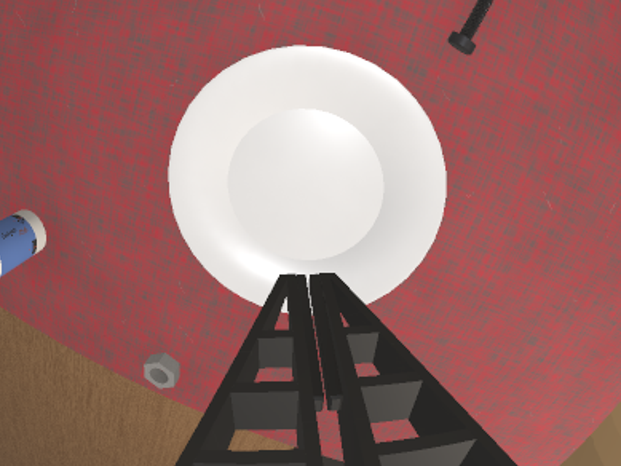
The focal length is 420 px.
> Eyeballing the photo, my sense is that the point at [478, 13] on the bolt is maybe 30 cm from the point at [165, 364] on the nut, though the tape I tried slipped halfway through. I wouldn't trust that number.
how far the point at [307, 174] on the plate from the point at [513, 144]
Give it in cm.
15.4 cm.
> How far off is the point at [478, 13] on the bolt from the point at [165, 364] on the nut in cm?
39.4 cm.
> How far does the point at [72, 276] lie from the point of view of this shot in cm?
36.5 cm.
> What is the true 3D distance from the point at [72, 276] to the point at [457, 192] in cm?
35.8 cm.
